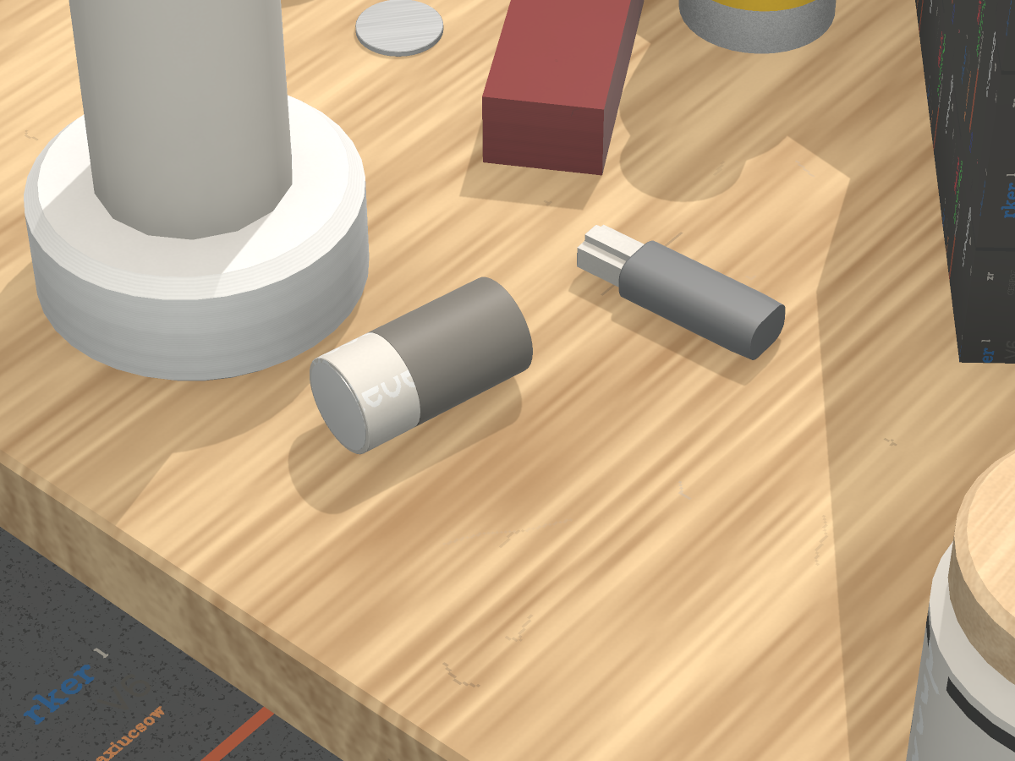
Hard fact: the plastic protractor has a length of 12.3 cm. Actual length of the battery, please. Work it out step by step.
Depth ≈ 70.4 cm
Opposite edges: (322, 414), (522, 314)
Size in the image = √((522 - 322)² + (414 - 314)²) = 224 px
Focal length ≈ 2860 px
Physical size = depth × size in the image / focal length = 70.4 × 224 / 2860 = 5.5 cm
